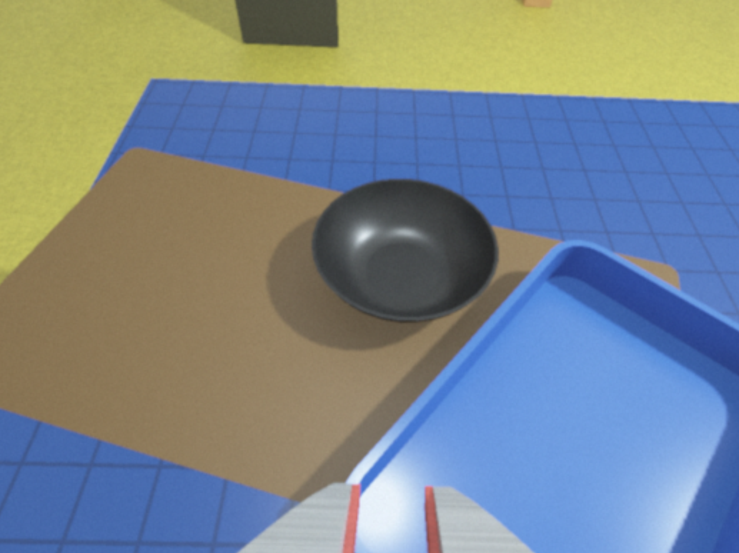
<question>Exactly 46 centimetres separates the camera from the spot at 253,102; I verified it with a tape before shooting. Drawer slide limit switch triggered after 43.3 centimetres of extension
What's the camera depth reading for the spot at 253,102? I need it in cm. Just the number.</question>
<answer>46</answer>
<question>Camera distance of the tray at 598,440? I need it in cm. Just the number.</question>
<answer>27.1</answer>
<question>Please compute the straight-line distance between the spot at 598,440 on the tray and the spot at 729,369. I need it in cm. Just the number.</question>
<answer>10.2</answer>
